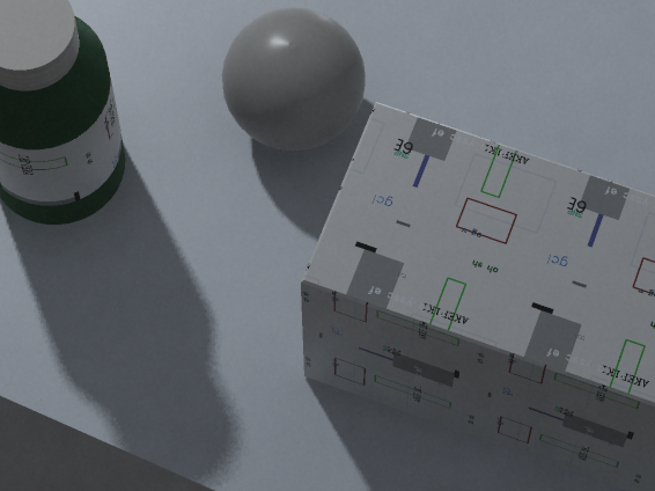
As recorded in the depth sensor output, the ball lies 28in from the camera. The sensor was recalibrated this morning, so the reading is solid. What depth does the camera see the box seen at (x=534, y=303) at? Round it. roughly 25in
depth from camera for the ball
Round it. 28in
